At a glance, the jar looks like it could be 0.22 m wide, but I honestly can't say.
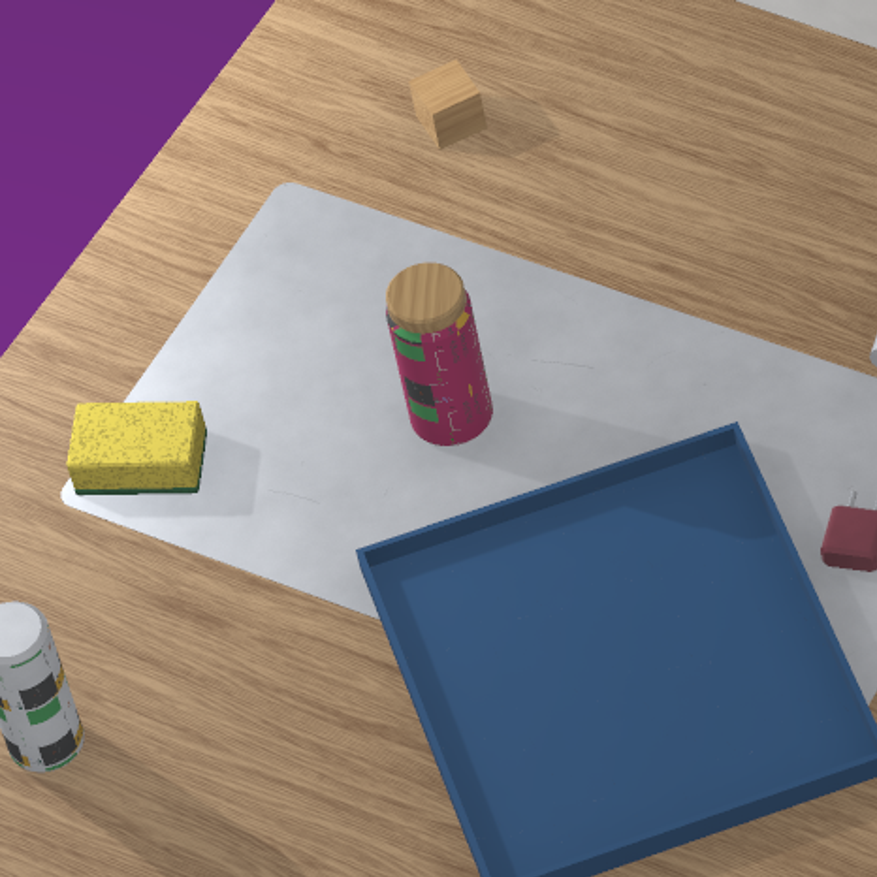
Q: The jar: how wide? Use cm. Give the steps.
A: Depth: about 366.4 cm
Edge pixels: (397, 363), (479, 344)
Size in pixels = sqrt((479 - 397)^2 + (363 - 344)^2) = 84 px
Focal length: about 5230 px
True size = depth * size in pixels / focal length = 366.4 * 84 / 5230 = 5.9 cm
